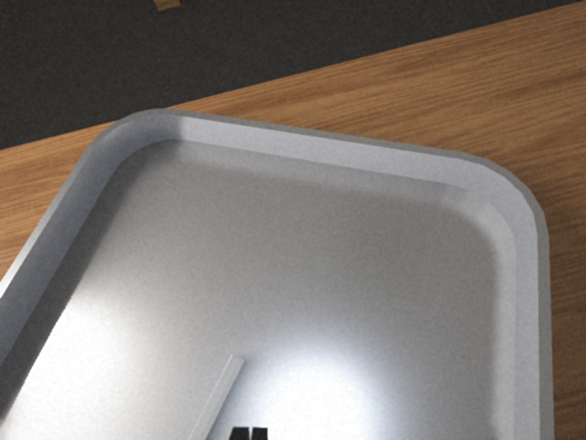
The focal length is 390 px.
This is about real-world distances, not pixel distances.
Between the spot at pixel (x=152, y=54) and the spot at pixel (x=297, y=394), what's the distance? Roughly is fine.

approx. 71 inches

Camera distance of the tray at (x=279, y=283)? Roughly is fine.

approx. 7 inches

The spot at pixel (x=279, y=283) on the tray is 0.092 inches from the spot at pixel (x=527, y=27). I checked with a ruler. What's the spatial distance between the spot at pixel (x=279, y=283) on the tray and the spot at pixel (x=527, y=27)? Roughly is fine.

It looks closer to 9 inches, so I'd double-check that 0.092 inches.

